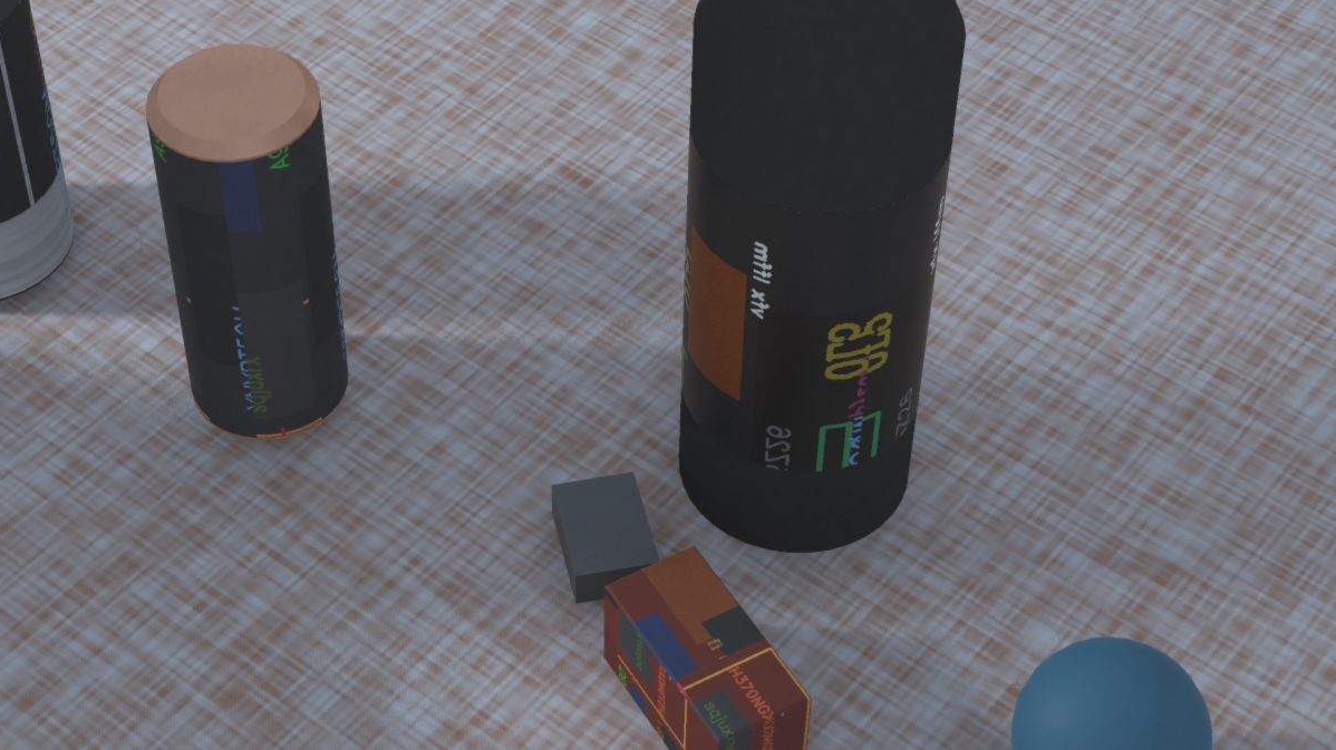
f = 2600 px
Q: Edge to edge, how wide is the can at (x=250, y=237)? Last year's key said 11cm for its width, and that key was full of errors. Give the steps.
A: Depth ≈ 81.7 cm
Edge pixels: (170, 255), (333, 228)
Apparent span = √((333 − 170)² + (255 − 228)²) = 165 px
Actual span = depth × apparent span / focal length = 81.7 × 165 / 2600 = 5.2 cm
